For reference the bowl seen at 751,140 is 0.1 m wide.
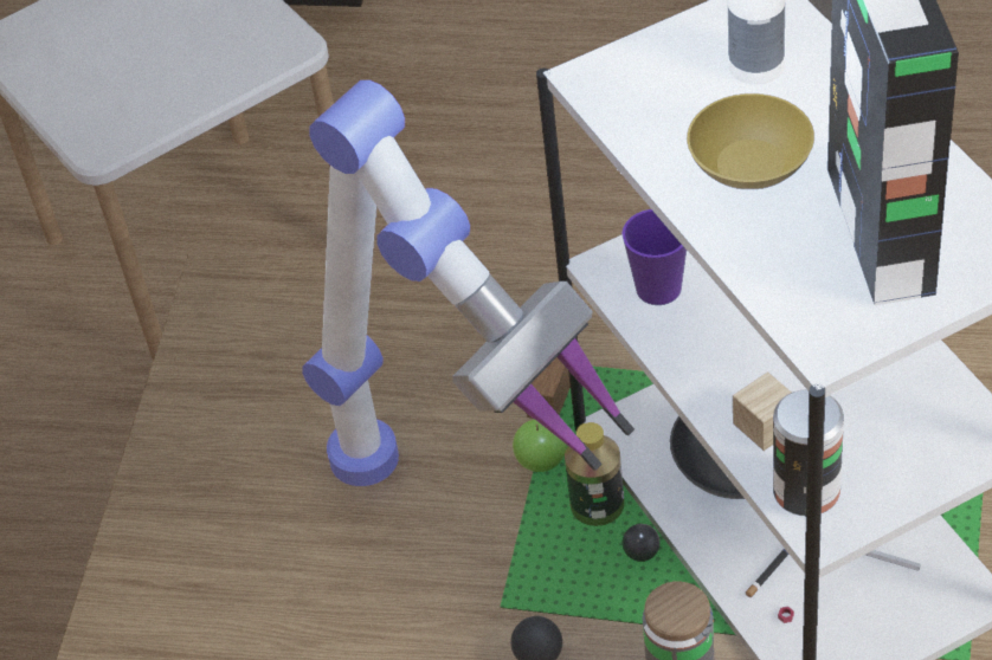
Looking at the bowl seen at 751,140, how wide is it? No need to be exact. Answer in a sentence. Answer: It's 0.1 m, as stated.
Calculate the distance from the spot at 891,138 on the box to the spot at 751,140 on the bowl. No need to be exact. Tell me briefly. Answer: 0.3 m
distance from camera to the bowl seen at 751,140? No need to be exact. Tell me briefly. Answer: 1.7 m from the camera.
